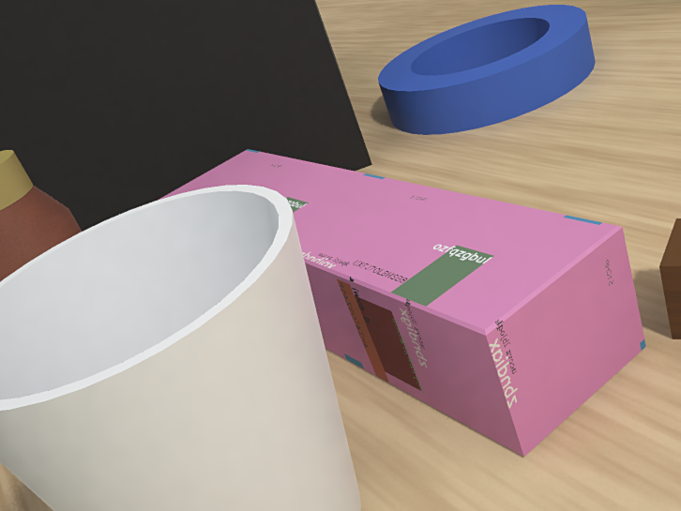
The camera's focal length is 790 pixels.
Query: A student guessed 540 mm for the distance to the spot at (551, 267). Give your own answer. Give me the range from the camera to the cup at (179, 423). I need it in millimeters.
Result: 142
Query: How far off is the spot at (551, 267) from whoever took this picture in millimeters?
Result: 188
